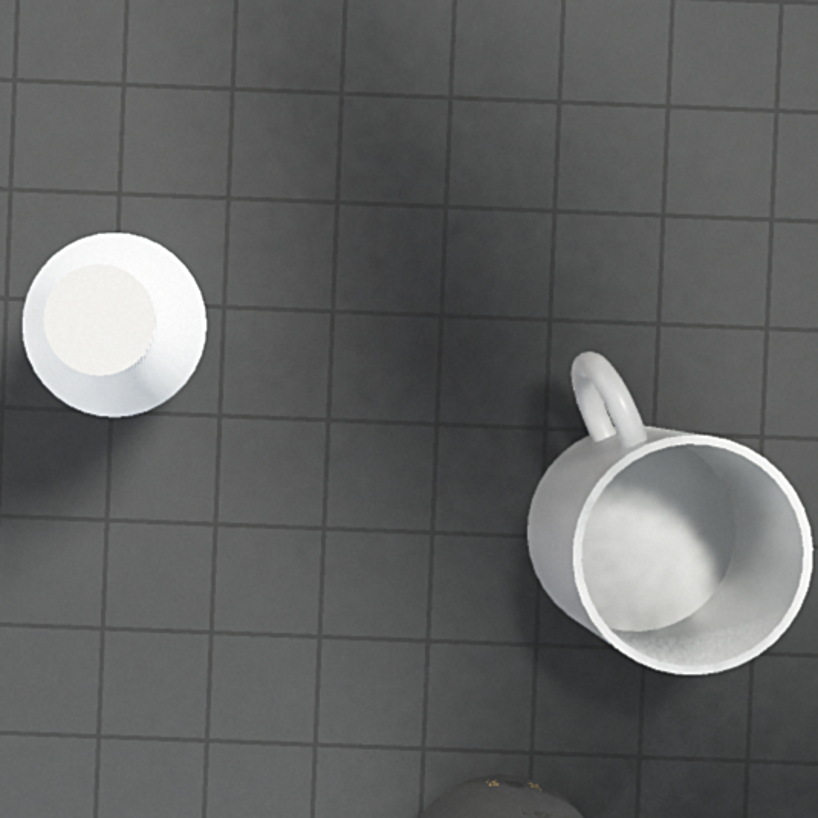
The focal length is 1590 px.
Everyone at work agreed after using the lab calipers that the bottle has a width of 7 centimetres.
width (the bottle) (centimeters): 7
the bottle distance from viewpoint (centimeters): 51.4
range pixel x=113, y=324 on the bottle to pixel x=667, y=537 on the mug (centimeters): 39.3
